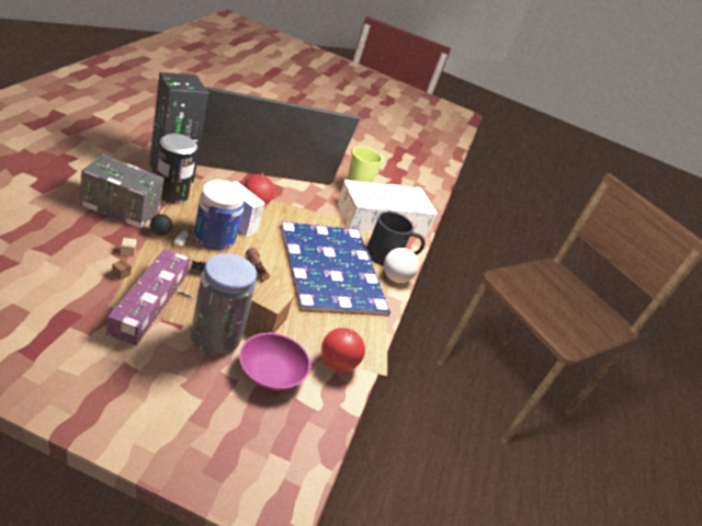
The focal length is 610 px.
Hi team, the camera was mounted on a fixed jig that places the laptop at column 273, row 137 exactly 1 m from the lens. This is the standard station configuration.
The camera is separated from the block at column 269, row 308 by 0.744 m.
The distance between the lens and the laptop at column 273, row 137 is 1 m.
